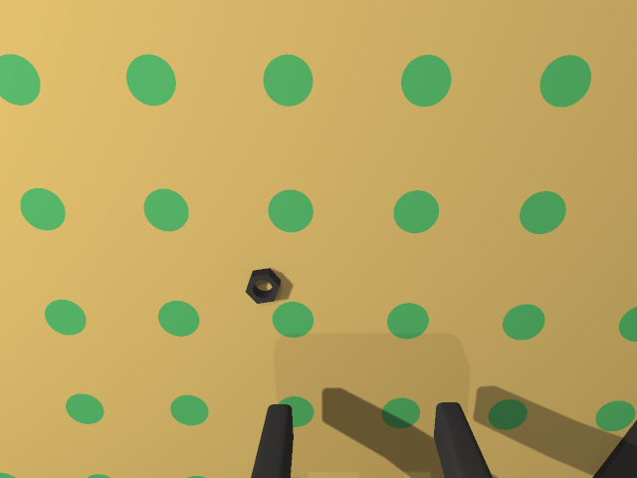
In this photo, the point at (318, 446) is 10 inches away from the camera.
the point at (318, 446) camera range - 10 inches
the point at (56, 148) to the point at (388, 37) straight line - 5 inches
